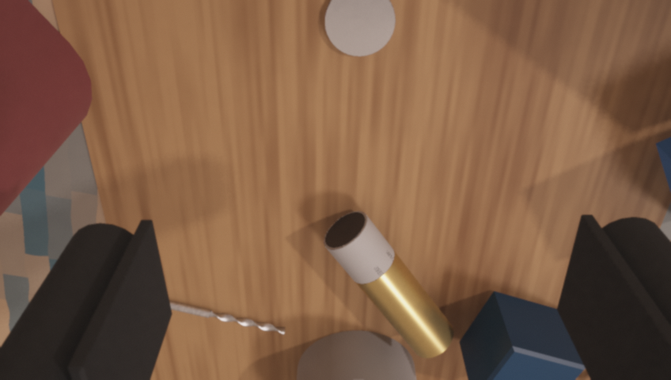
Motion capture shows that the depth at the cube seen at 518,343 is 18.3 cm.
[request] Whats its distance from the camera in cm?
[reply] 18.3 cm
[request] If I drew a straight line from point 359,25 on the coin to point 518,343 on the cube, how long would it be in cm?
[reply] 11.1 cm
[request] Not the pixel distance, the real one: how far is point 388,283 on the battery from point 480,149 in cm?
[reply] 5.1 cm
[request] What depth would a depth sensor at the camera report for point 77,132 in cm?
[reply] 17.1 cm
